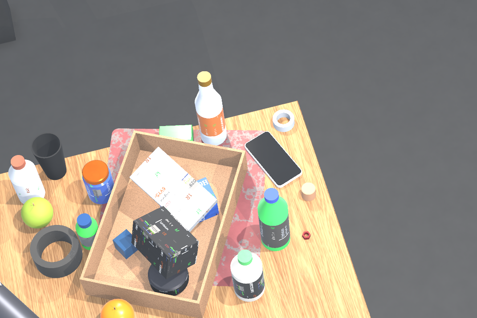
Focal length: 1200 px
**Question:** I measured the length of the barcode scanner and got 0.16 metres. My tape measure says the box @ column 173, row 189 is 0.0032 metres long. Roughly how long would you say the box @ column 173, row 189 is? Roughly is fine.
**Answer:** 0.0032 metres can't be right. It looks like about 0.2 metres.

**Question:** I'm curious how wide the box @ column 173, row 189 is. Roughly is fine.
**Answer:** 0.1 metres.

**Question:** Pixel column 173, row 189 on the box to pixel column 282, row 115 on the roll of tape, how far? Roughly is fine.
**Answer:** 0.4 metres.

